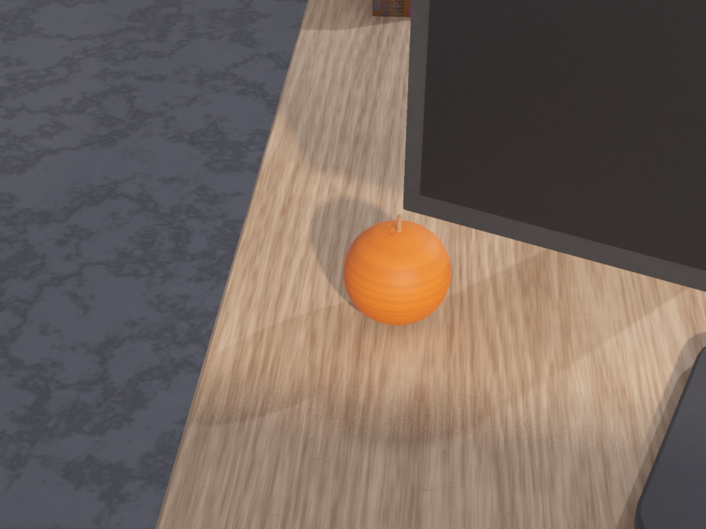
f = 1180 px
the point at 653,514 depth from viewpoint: 21 in.
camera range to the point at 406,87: 35 in.
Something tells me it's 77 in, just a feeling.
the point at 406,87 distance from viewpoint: 35 in.
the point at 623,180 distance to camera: 21 in.
